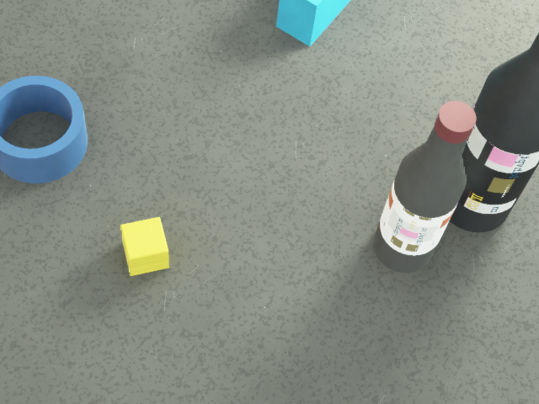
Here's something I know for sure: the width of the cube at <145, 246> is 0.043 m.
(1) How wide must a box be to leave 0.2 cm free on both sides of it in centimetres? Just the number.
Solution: 4.7
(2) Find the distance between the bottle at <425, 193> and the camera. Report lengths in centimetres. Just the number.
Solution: 96.4
